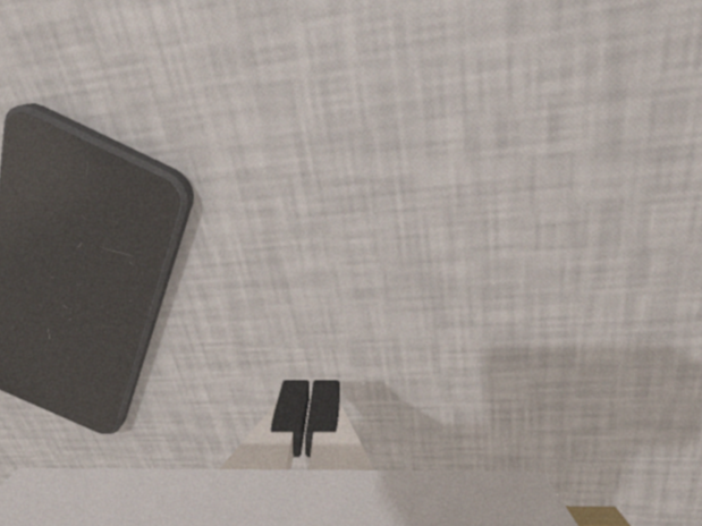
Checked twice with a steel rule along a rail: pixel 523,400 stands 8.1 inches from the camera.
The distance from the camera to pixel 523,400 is 8.1 inches.
